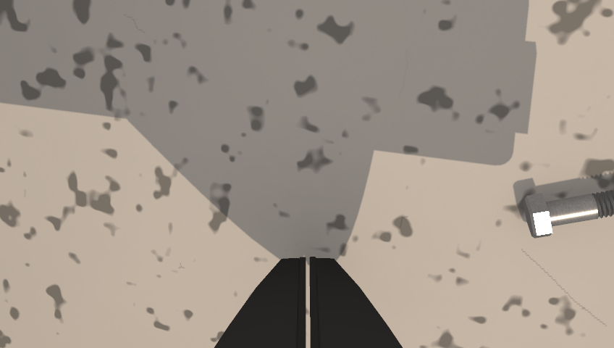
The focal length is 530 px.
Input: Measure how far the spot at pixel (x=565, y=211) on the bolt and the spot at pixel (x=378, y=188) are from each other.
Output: I'd say 4.3 centimeters.
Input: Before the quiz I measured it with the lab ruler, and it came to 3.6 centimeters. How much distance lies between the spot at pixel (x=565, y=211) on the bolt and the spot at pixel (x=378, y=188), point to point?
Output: Straight line: 3.6 centimeters.
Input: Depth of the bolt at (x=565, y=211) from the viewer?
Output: That's 9.9 centimeters.
